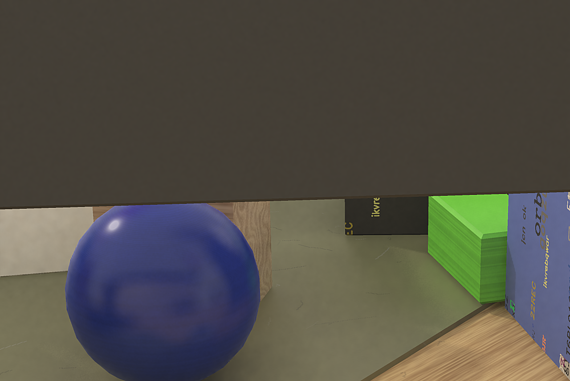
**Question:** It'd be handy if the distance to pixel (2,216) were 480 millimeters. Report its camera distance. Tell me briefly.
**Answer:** About 523 millimeters from the camera.

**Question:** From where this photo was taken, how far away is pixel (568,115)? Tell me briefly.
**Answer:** 302 millimeters from the camera.

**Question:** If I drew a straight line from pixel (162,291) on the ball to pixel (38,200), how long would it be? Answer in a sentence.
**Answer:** That's roughly 96 millimeters.

